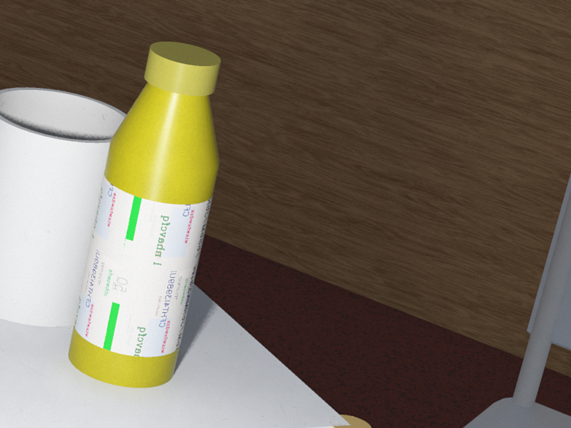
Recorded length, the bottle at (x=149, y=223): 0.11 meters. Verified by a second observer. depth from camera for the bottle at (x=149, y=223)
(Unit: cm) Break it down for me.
Real size ≈ 11.0 cm (as stated)
Endpoints: (117, 385), (187, 44)
Size in the image = sqrt((187 - 117)^2 + (385 - 44)^2) = 348 px
Focal length ≈ 2230 px
Distance from the camera = focal length * real size / size in the image = 2230 * 11.0 / 348 = 70.5 cm
